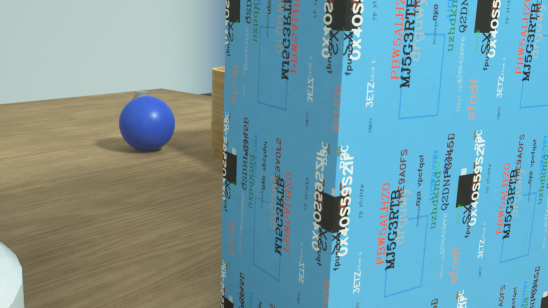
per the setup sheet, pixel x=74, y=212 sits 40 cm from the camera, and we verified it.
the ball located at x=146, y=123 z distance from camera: 54.6 cm
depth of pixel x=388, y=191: 20.7 cm
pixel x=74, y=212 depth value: 40 cm
